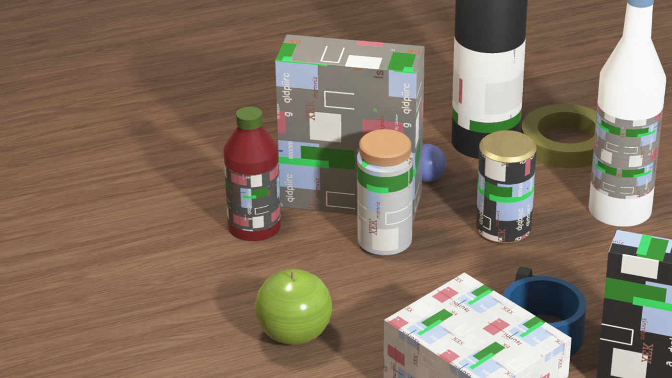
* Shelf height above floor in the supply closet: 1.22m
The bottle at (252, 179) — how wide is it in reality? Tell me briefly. Maybe 0.06m.
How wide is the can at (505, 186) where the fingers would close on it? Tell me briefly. 0.07m, roughly.
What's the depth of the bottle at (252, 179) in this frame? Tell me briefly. Estimated at 2.04m.
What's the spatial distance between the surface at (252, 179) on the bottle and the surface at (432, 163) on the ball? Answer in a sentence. The distance is about 0.25m.
